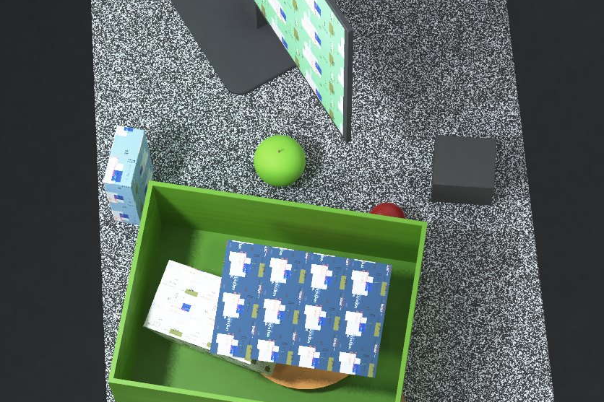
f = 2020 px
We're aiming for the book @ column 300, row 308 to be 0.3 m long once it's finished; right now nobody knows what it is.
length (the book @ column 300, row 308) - 0.2 m
